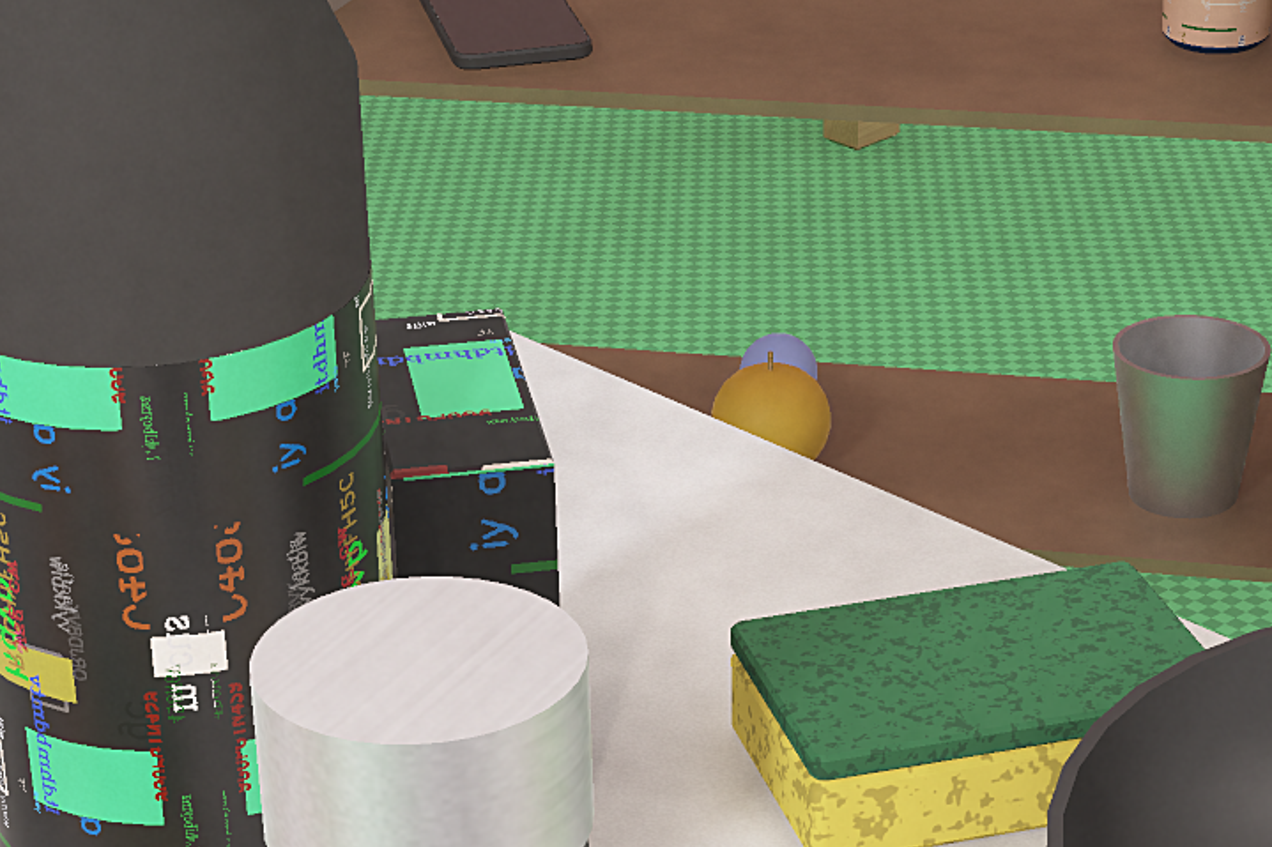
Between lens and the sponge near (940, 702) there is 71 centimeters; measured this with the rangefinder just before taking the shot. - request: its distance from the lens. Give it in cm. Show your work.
Distance from the camera = 71.0 cm (given)
Answer: 71.0 cm
